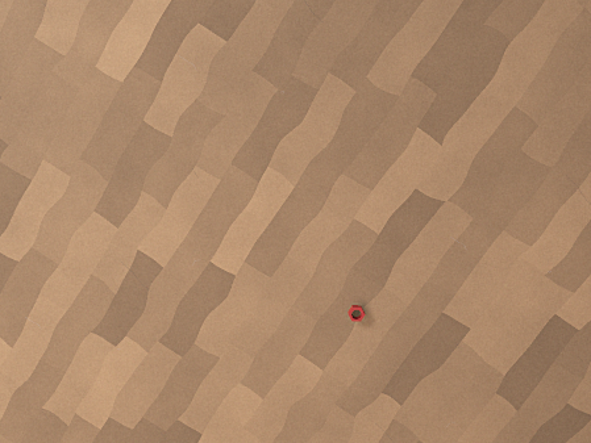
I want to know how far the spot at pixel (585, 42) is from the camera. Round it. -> 36 centimeters
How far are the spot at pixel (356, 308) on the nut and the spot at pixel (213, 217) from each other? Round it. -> 11 centimeters
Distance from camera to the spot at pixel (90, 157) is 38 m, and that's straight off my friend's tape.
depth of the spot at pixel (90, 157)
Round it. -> Roughly 38 centimeters. The 38 m figure must have the wrong number or unit.
